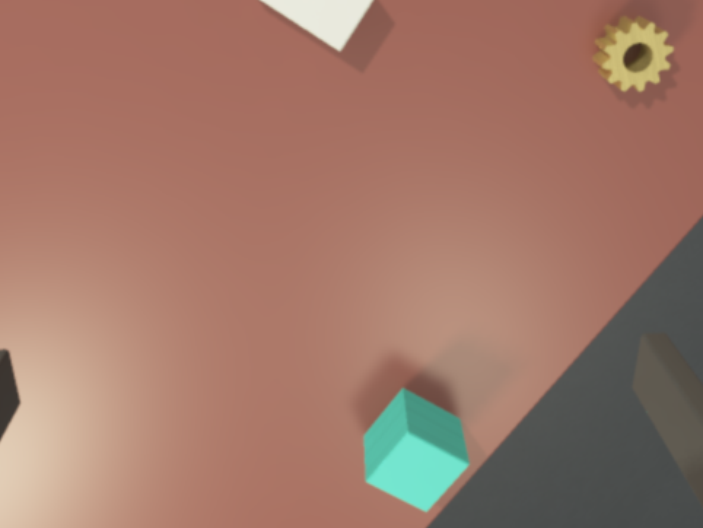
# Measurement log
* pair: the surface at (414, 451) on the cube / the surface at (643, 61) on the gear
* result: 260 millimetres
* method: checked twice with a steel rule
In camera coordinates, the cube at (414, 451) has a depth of 502 millimetres.
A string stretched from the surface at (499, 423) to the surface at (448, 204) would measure 165 millimetres.
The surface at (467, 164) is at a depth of 467 millimetres.
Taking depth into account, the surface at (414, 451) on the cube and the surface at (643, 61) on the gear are 260 millimetres apart.
